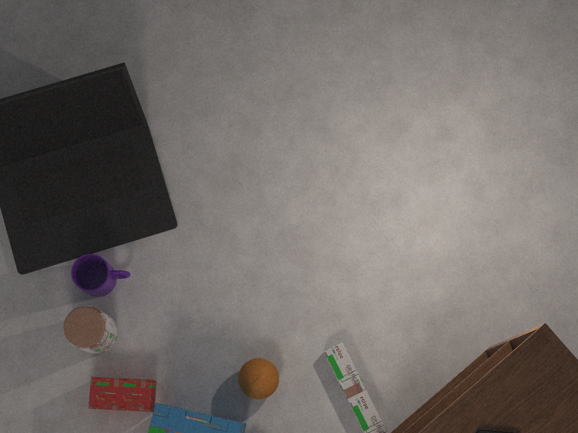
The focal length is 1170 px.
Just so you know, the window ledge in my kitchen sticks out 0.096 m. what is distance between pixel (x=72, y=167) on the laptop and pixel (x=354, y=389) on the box 0.77 m
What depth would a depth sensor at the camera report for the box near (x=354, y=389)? 2.4 m
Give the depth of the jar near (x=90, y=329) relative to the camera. 2.31 m
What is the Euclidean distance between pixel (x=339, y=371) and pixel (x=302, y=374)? 0.09 m
